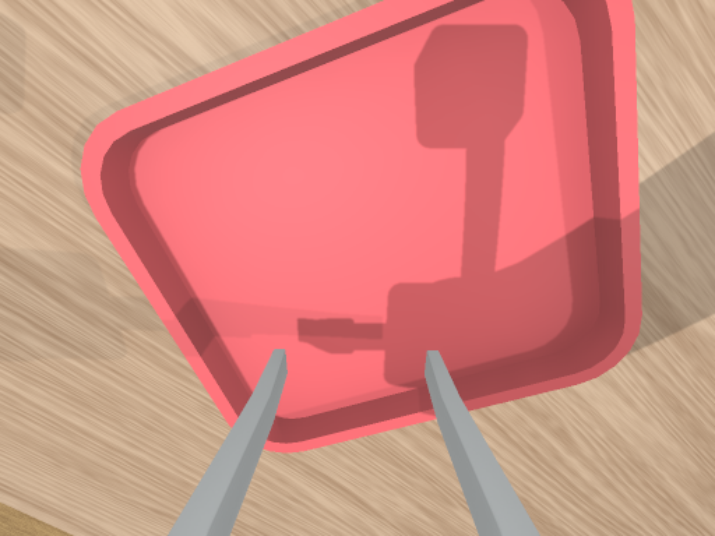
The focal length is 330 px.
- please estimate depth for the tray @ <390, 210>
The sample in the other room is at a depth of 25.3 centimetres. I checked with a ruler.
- approx. 15.5 centimetres
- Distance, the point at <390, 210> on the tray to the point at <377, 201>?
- approx. 0.7 centimetres
